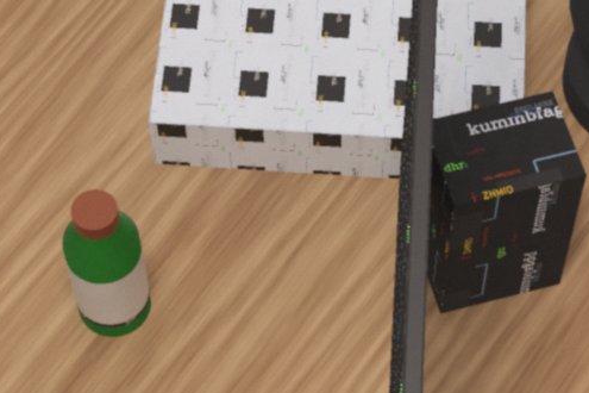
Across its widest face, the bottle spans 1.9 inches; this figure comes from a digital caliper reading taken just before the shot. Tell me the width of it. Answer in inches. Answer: 1.9 inches
